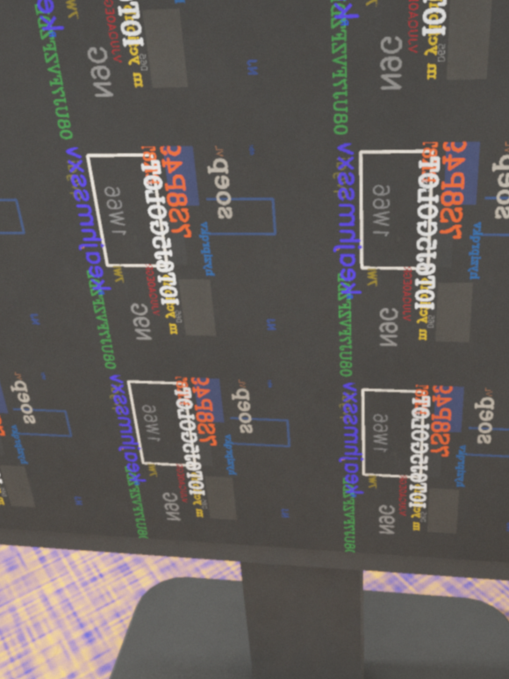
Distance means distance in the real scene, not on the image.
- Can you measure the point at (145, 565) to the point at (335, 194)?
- 340 millimeters
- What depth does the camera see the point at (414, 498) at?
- 316 millimeters
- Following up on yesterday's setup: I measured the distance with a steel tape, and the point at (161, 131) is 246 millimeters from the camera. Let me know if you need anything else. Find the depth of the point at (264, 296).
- 271 millimeters
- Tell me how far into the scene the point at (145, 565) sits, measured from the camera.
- 501 millimeters
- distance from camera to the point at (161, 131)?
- 246 millimeters
